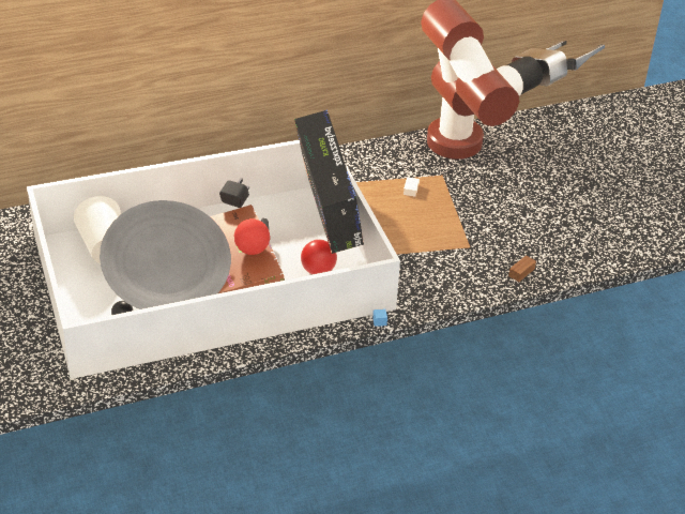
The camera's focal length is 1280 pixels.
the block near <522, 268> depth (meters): 2.43
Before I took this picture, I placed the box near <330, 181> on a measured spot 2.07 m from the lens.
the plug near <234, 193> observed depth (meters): 2.21
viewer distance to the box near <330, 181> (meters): 2.07
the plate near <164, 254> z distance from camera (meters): 2.11
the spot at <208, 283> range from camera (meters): 2.09
